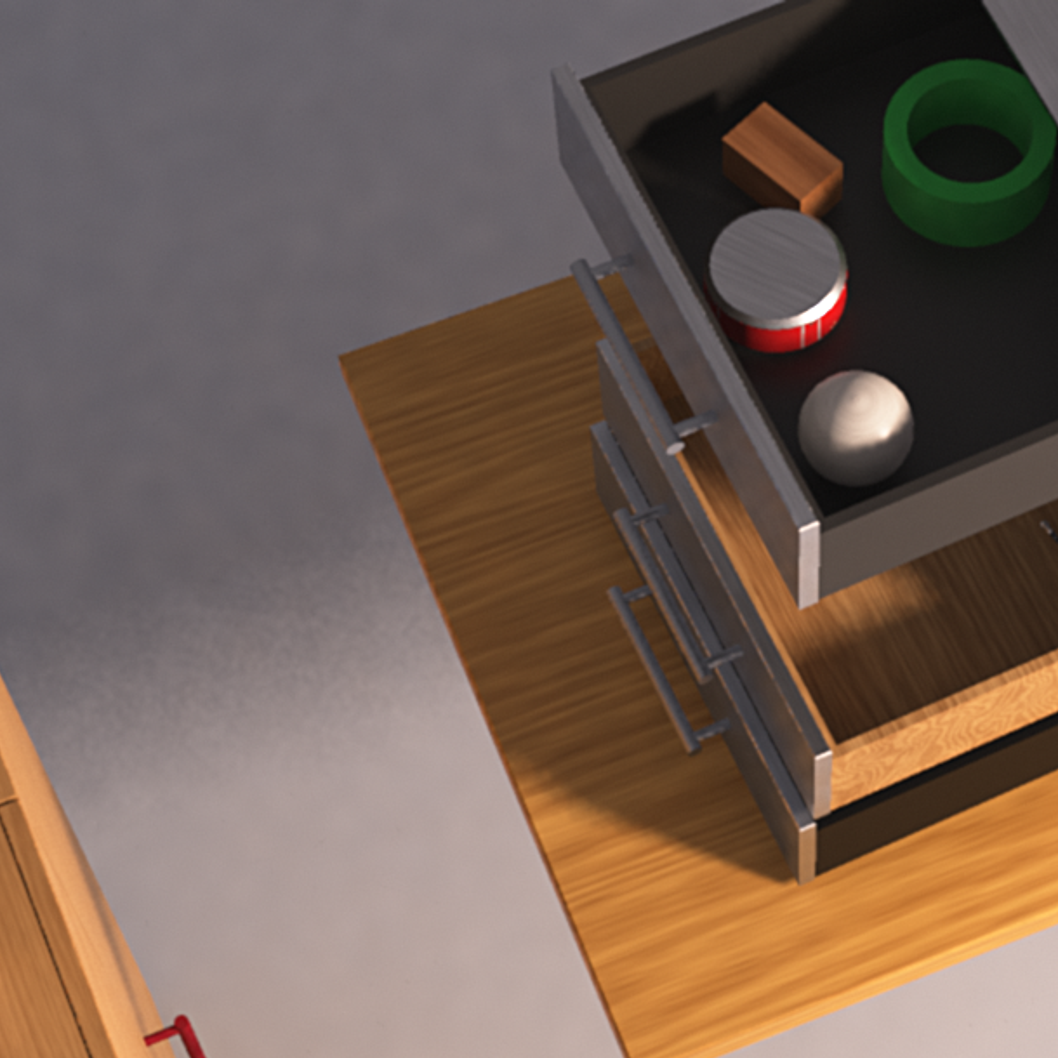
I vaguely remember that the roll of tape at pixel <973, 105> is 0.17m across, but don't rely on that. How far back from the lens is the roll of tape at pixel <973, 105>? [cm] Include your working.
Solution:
Real size ≈ 10.2 cm
Edges: (883, 152), (1053, 152)
Apparent size = 1053 - 883 = 170 px
Focal length ≈ 3450 px
Distance from the camera = focal length × real size / apparent size = 3450 × 10.2 / 170 = 207.0 cm
